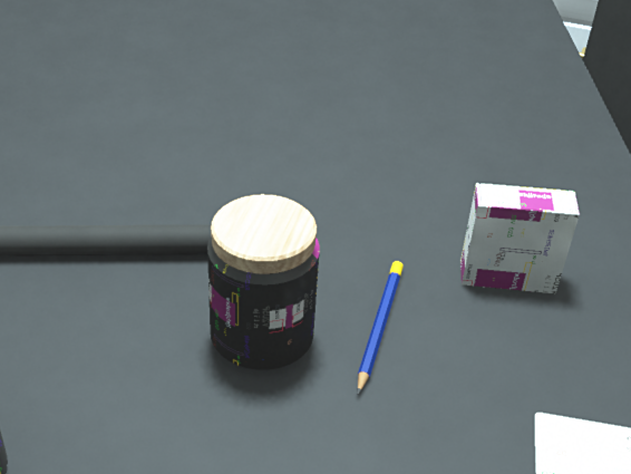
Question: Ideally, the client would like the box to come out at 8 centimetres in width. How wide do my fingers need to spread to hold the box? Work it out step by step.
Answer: Depth ≈ 70.0 cm
Edge pixels: (466, 233), (570, 243)
Span in pixels = √((570 - 466)² + (243 - 233)²) = 104 px
Focal length ≈ 920 px
Actual span = depth × span in pixels / focal length = 70.0 × 104 / 920 = 7.9 cm
